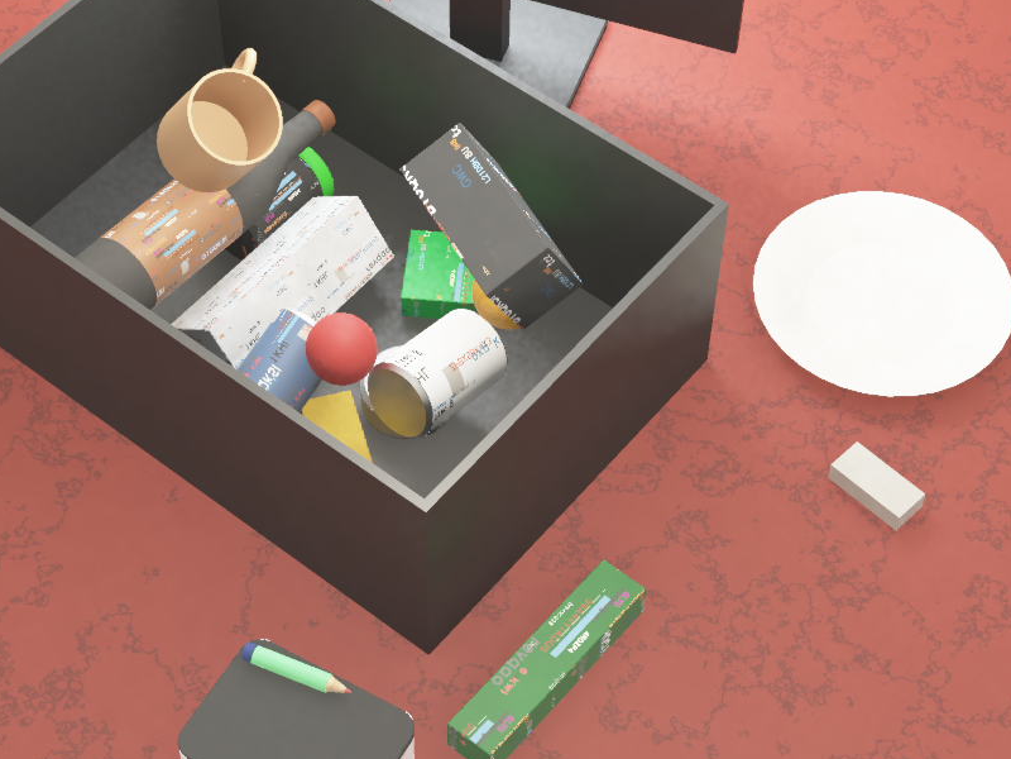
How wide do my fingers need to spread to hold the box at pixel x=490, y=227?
0.07 m
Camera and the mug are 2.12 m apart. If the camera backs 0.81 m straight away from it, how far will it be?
2.93 m
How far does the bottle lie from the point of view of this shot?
2.09 m
